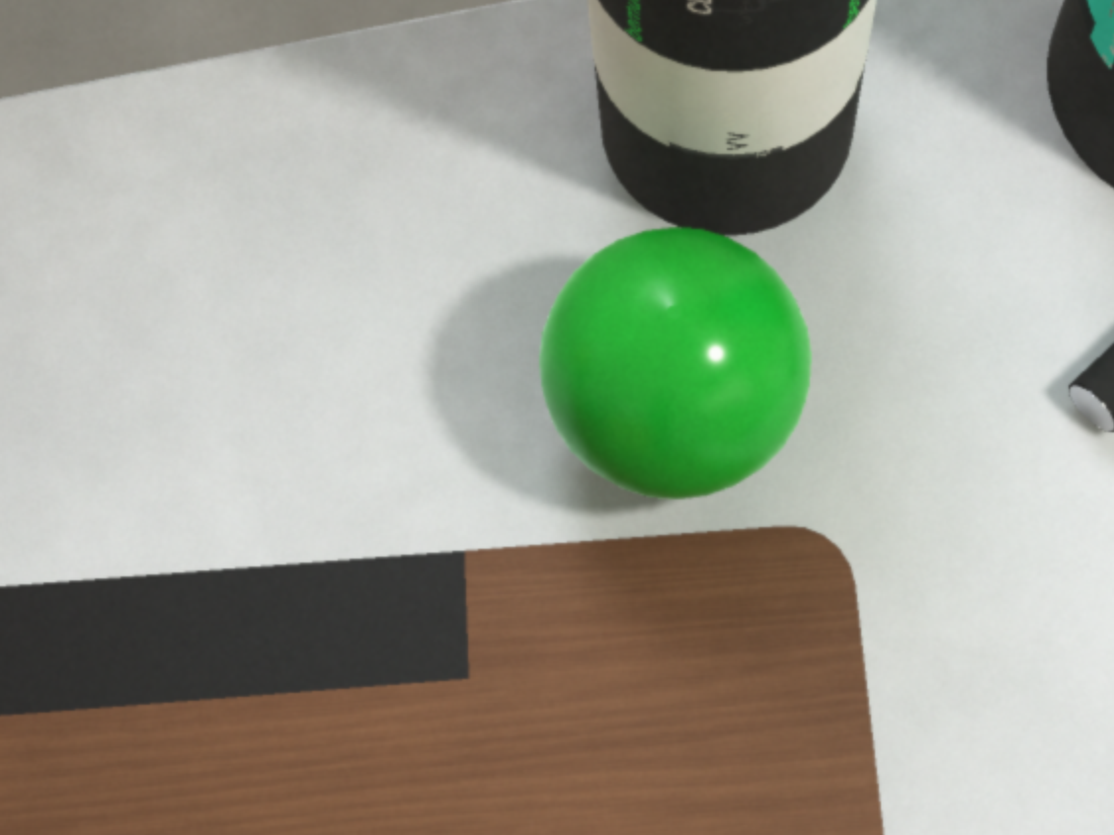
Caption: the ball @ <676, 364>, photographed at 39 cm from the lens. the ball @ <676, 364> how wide The span of the ball @ <676, 364> from edge to edge is 5.8 cm.
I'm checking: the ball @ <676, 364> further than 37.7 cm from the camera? Yes
